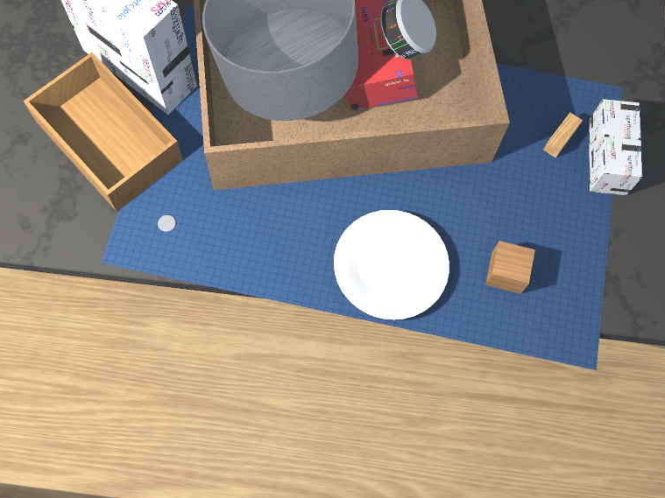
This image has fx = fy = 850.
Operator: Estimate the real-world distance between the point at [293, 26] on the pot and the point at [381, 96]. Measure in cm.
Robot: Close to 16.2 cm.
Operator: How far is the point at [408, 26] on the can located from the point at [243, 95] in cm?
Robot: ~24 cm
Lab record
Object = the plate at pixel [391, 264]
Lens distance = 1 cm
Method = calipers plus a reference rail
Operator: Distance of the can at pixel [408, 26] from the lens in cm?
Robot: About 111.8 cm.
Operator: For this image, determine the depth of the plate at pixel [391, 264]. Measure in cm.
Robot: That 1 cm doesn't fit this picture. I'd estimate 115.9 cm.
